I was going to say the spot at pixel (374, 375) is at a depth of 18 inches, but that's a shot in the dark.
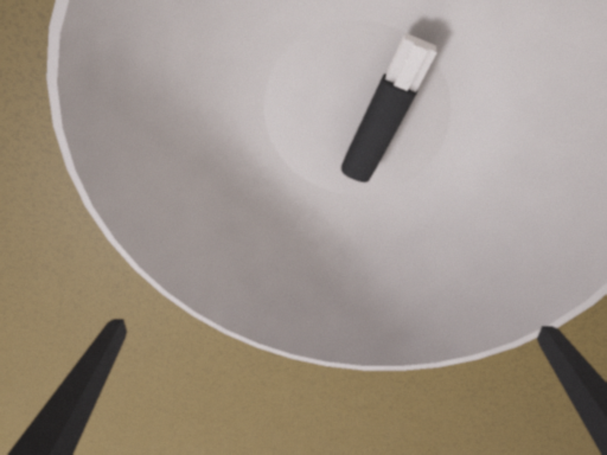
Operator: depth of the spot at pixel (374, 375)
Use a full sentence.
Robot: The camera depth at the spot at pixel (374, 375) is 11.7 inches.
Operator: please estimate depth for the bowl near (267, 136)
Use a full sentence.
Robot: The camera is separated from the bowl near (267, 136) by 7.5 inches.
